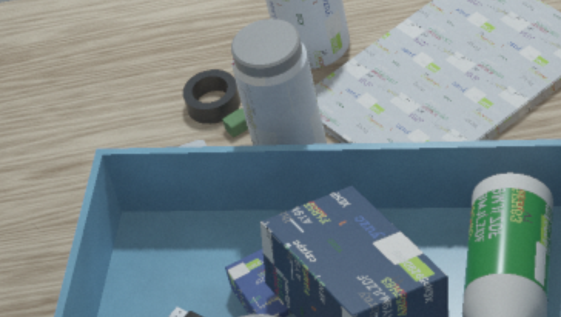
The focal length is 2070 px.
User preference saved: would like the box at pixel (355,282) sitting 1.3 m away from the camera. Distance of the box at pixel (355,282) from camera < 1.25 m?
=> Nope.
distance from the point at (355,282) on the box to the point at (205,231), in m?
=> 0.23 m.
